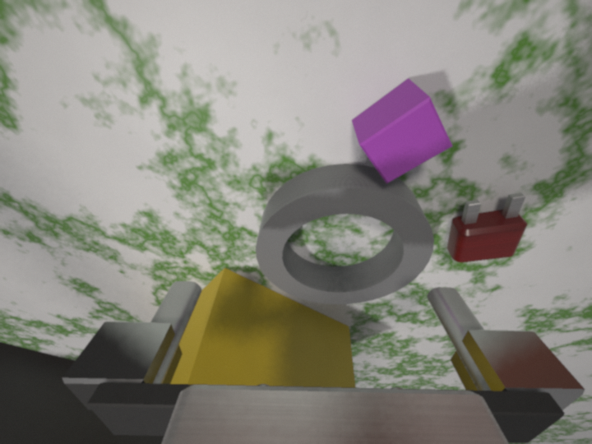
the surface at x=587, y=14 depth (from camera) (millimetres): 96
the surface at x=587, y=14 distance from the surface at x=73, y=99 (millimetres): 225
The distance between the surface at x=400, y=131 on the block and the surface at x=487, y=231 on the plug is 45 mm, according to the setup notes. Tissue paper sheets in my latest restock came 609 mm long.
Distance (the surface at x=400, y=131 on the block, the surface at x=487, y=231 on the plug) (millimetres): 45
